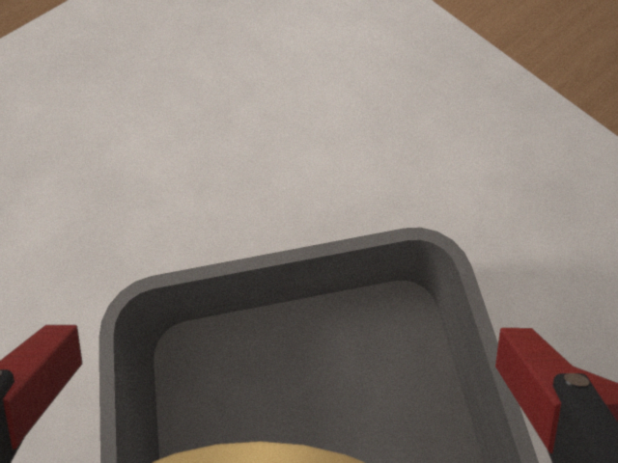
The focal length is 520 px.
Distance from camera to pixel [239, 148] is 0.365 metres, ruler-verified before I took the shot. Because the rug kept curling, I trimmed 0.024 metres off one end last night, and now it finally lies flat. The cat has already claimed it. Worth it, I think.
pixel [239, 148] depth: 0.365 metres
